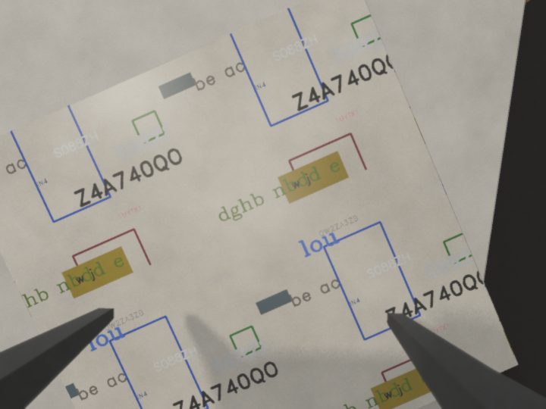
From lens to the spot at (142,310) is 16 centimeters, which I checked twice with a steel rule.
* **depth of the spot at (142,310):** 16 centimeters
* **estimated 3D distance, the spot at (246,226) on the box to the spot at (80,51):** 13 centimeters
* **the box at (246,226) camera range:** 15.9 centimeters
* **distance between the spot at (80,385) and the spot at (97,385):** 0.7 centimeters
